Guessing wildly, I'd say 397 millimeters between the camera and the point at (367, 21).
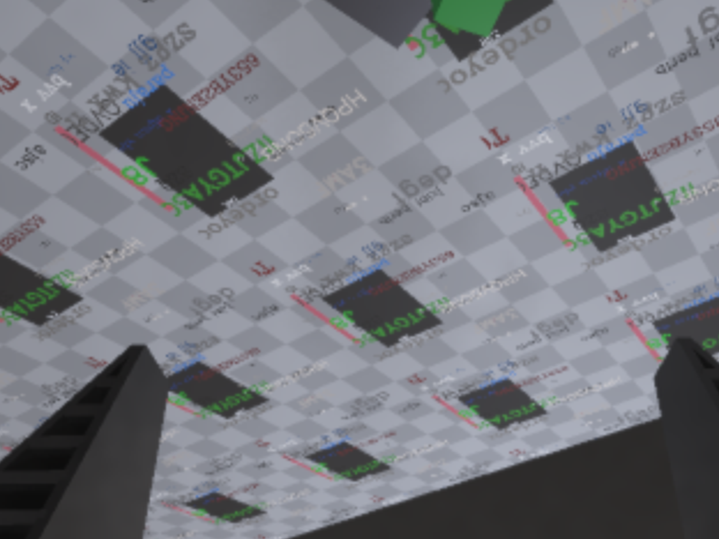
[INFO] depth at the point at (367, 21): 340 millimeters
